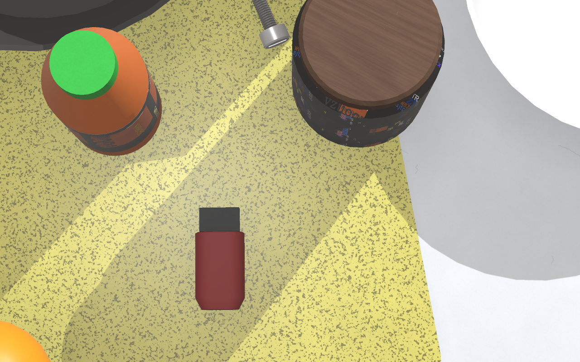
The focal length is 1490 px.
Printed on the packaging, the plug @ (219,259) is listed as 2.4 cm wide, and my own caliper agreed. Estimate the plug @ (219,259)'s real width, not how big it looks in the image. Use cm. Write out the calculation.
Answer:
Physical span ≈ 2.4 cm, as given
No estimate is needed, so the answer is 2.4 cm.
